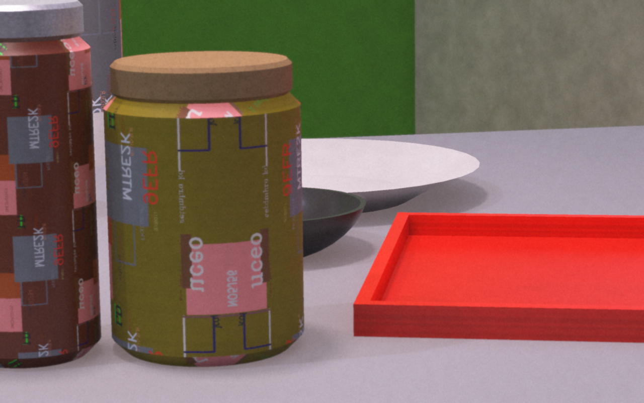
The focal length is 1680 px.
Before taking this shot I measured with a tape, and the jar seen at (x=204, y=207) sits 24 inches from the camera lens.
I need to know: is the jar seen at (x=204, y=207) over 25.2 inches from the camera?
no
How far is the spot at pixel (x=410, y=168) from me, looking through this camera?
39.8 inches
